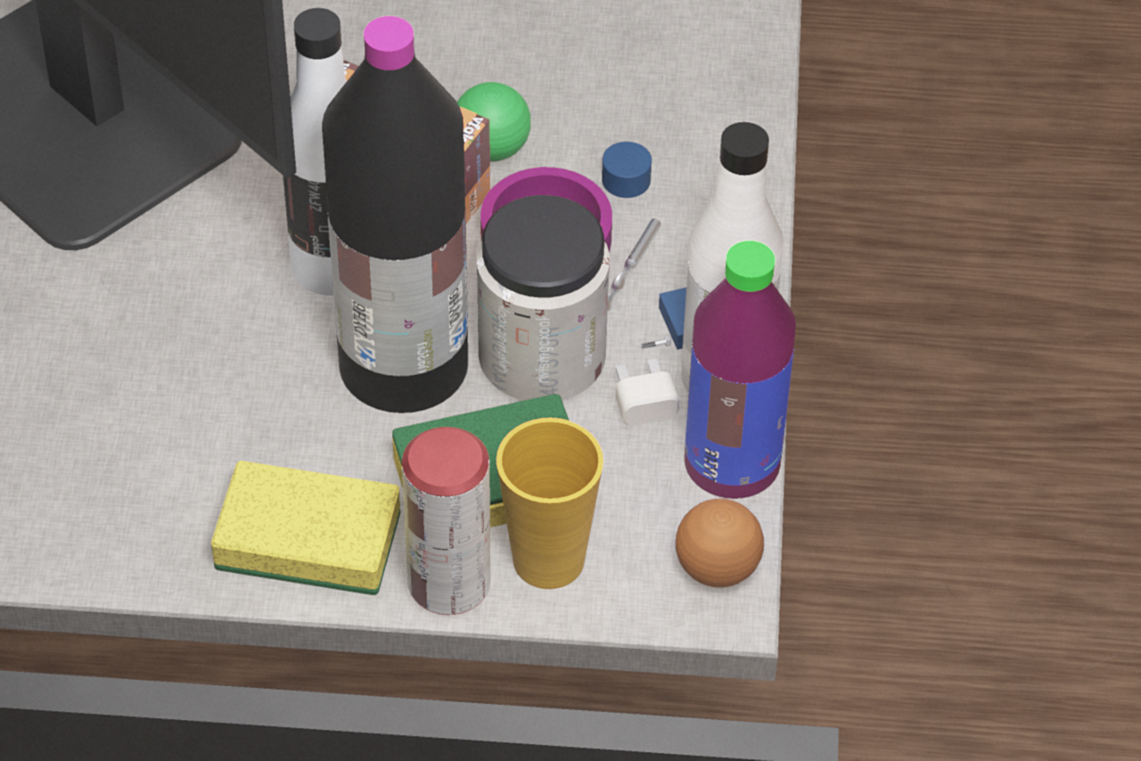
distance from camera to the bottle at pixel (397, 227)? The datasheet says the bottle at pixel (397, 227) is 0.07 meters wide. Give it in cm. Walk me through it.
Actual size ≈ 7.0 cm (from the question)
Edges: (328, 216), (465, 213)
Apparent size = √((465 − 328)² + (216 − 213)²) = 137 px
Focal length ≈ 3060 px
Distance from the camera = focal length × actual size ÷ apparent size = 3060 × 7.0 ÷ 137 = 156.4 cm
